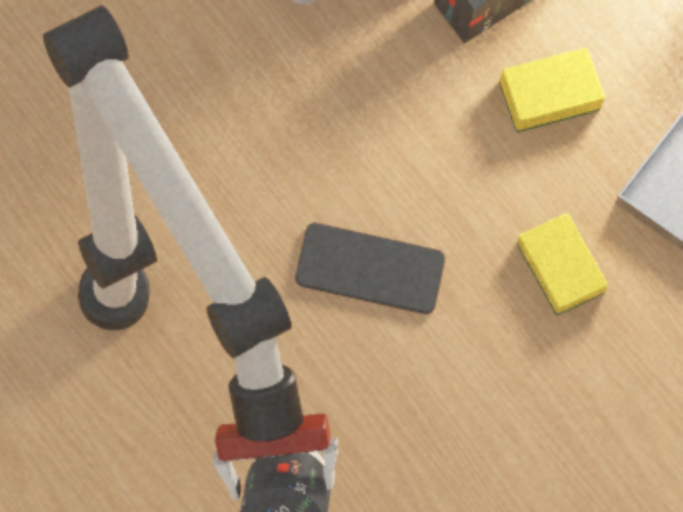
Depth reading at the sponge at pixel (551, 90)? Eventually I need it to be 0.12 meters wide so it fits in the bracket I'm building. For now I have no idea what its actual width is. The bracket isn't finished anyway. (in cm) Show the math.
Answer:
Physical span: about 7.3 cm
Edges: (543, 58), (559, 119)
Apparent span = sqrt((559 - 543)^2 + (119 - 58)^2) = 63 px
Focal length: about 4090 px
Depth = focal length * physical span / apparent span = 4090 * 7.3 / 63 = 473.9 cm
